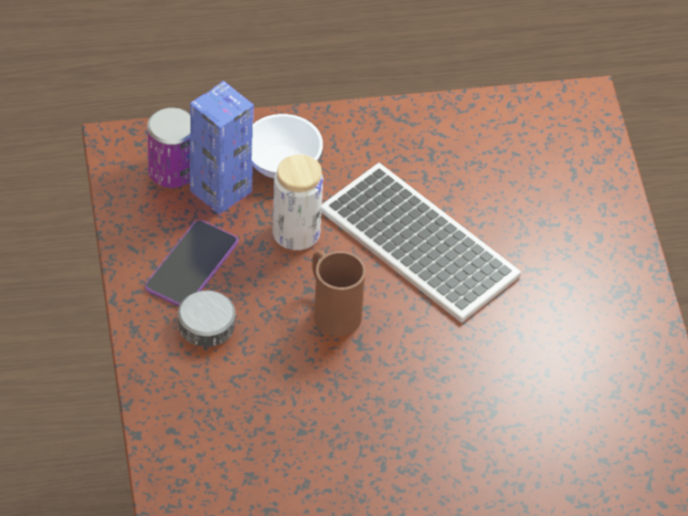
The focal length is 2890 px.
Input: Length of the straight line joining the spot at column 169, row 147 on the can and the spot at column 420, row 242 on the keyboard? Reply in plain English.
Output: Just about 1.3 ft.
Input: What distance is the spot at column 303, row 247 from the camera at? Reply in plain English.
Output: Close to 14.4 ft.
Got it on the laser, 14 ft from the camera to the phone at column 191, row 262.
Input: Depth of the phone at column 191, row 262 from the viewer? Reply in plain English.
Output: 14 ft.
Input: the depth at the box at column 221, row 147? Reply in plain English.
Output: 13.9 ft.
